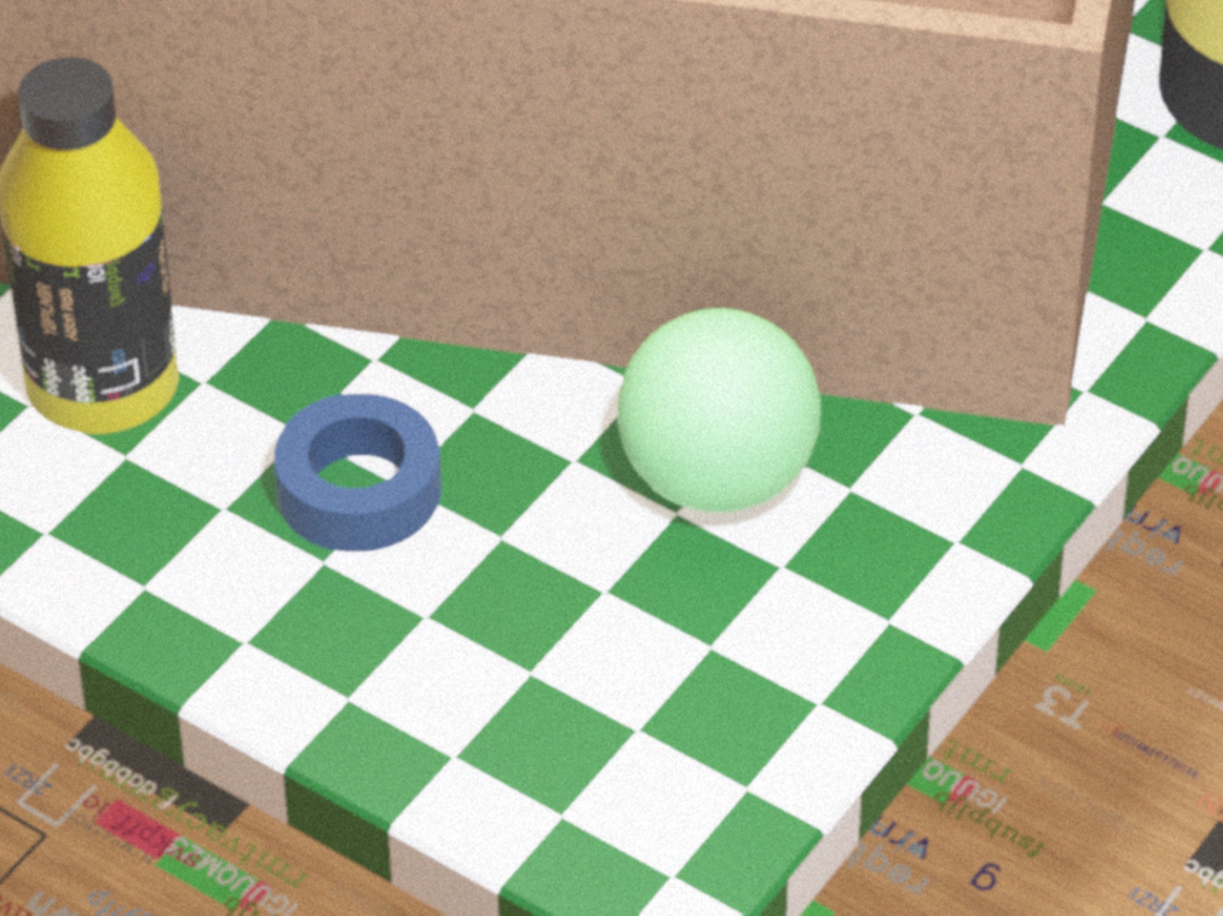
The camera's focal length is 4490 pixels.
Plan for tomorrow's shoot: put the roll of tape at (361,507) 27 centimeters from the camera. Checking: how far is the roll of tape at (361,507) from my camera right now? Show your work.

True size ≈ 5.3 cm
Endpoints: (276, 472), (439, 472)
Size in pixels = 439 - 276 = 163 px
Distance = focal length · true size / size in pixels = 4490 · 5.3 / 163 = 146.0 cm
